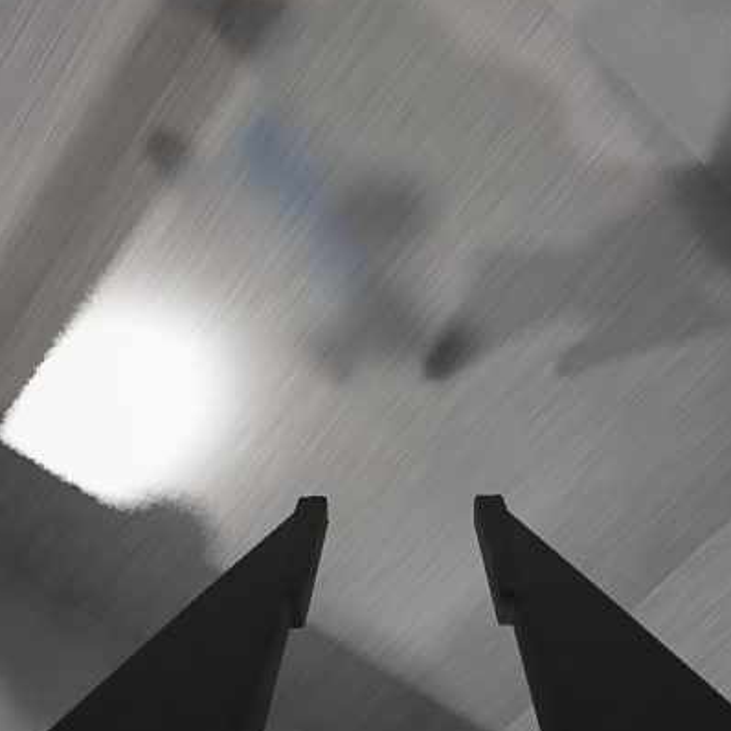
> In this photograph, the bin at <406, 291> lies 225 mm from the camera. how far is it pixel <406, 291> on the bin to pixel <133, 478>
I get 150 mm.
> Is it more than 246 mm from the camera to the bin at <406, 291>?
no
